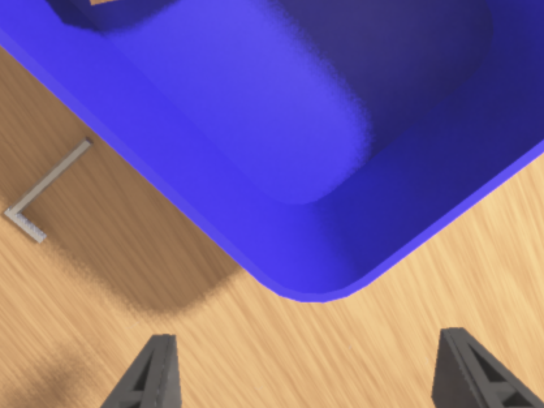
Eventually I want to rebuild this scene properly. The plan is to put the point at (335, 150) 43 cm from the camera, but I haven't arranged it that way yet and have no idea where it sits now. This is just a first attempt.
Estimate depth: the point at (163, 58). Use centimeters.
20.3

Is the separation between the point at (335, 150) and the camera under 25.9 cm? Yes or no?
yes

